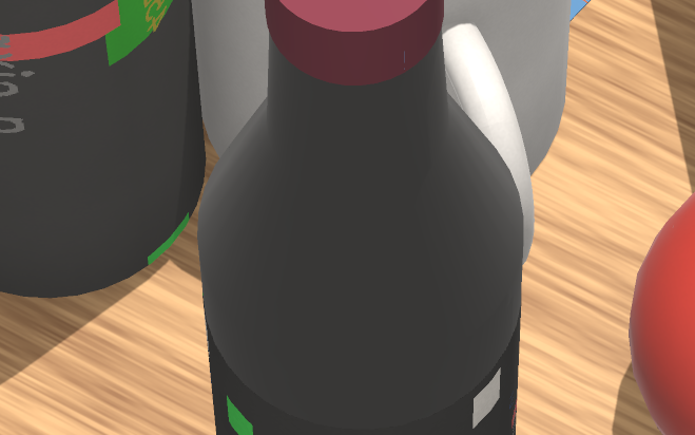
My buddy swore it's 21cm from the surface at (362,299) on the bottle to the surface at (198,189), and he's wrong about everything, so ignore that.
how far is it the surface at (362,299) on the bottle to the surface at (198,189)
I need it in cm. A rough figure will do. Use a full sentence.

The vector from the surface at (362,299) on the bottle to the surface at (198,189) has a length of 18cm.

